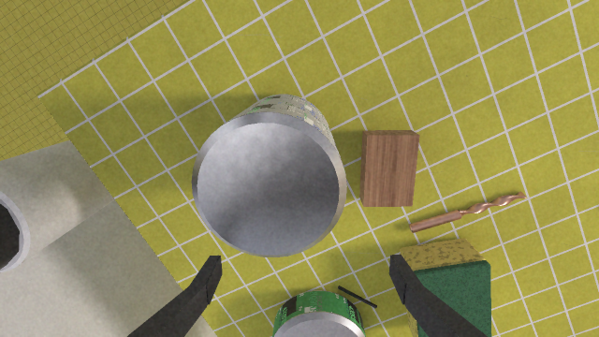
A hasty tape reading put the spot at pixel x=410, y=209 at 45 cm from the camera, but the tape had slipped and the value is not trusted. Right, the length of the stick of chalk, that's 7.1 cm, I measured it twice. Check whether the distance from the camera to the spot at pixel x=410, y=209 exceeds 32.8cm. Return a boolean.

False

